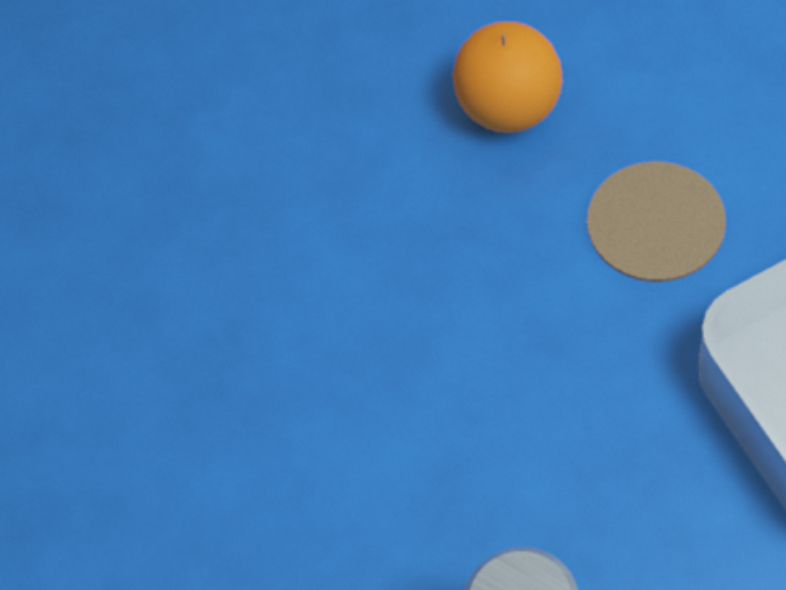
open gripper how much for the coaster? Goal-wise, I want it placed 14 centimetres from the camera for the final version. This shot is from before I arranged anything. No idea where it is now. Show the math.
Depth ≈ 104.1 cm
Endpoints: (588, 221), (724, 221)
Span in pixels = 724 − 588 = 136 px
Focal length ≈ 1420 px
Actual span = depth × span in pixels ÷ focal length = 104.1 × 136 ÷ 1420 = 10.0 cm
